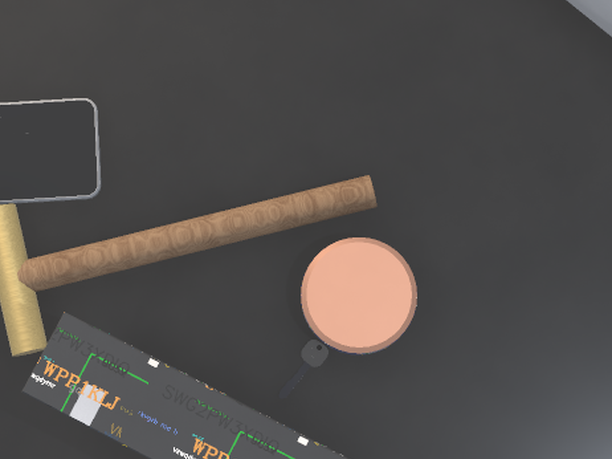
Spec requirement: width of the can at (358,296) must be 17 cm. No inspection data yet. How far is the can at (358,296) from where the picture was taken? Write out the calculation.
Actual size ≈ 8.4 cm
Edges: (301, 296), (416, 296)
Size in the image = 416 - 301 = 115 px
Focal length ≈ 1750 px
Depth = focal length × actual size / size in the image = 1750 × 8.4 / 115 = 127.8 cm
